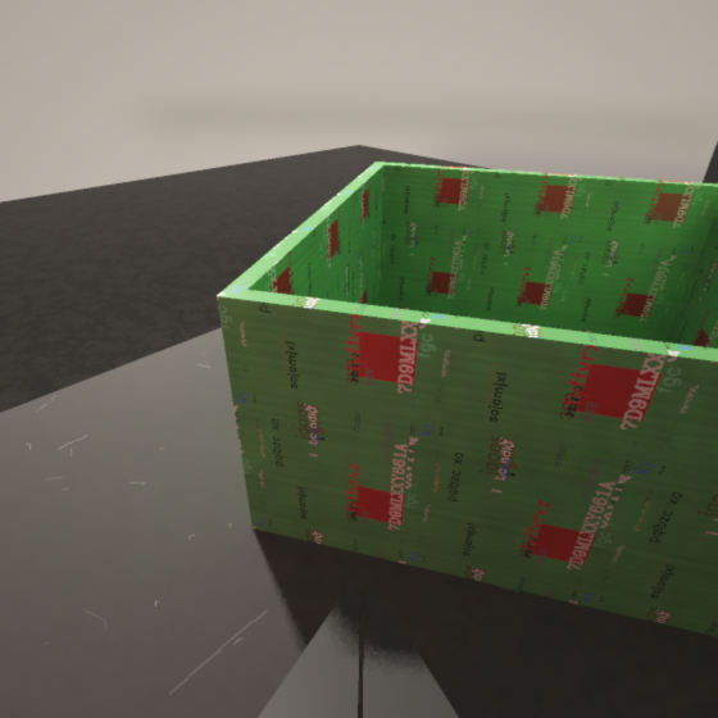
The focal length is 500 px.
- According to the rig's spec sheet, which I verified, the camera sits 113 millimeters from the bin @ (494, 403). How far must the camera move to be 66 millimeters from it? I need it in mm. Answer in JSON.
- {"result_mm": 47}
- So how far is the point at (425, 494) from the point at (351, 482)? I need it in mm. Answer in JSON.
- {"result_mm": 20}
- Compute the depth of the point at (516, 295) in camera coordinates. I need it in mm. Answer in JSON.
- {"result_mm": 266}
